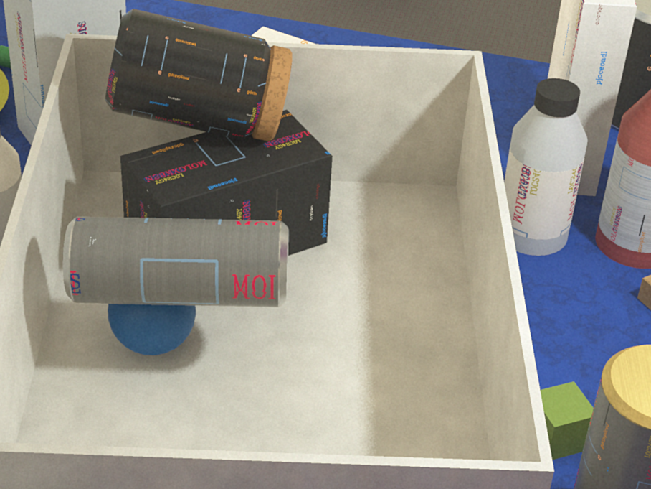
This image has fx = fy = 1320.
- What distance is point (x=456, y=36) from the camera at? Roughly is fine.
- Roughly 254 cm
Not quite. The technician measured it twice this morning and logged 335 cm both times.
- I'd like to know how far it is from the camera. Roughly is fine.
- 335 cm
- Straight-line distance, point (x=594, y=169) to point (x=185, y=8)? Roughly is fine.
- Roughly 57 cm
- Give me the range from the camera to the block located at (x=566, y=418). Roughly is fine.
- Roughly 106 cm
